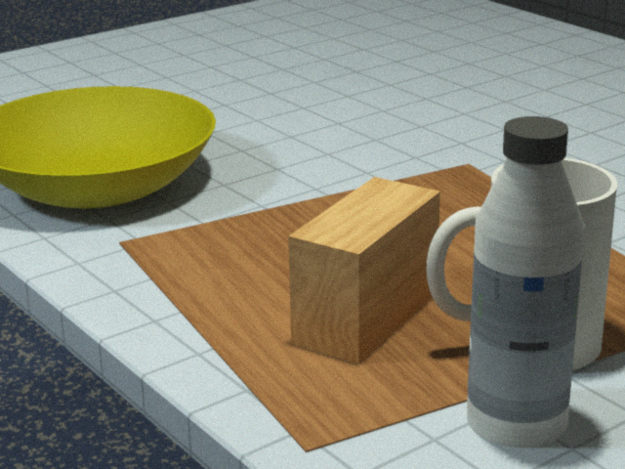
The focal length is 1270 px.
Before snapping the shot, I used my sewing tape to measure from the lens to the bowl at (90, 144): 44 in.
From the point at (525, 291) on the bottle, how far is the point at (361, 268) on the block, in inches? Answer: Approximately 5.1 in
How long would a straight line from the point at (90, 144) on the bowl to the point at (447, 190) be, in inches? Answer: Approximately 12.5 in
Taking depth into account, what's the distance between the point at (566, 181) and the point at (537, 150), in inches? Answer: Approximately 1.2 in
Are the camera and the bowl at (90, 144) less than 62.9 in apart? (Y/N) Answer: Y
